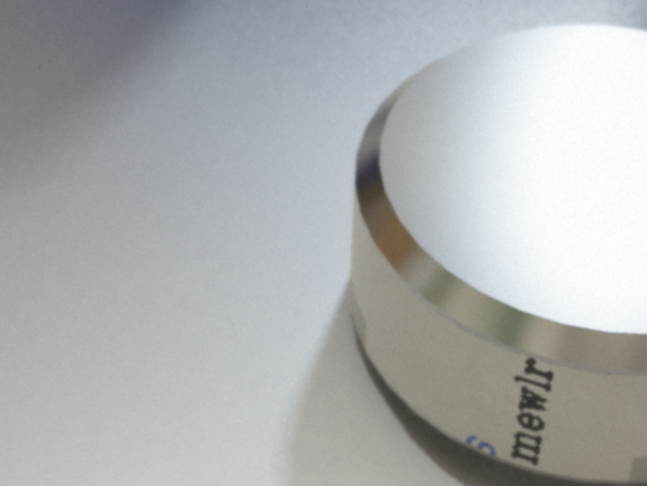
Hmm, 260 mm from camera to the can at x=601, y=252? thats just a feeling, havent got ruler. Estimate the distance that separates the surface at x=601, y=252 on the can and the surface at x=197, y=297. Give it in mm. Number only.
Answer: 78
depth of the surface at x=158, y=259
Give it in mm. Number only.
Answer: 298
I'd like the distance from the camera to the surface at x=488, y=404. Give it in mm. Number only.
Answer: 252
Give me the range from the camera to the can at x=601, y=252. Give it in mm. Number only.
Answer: 251
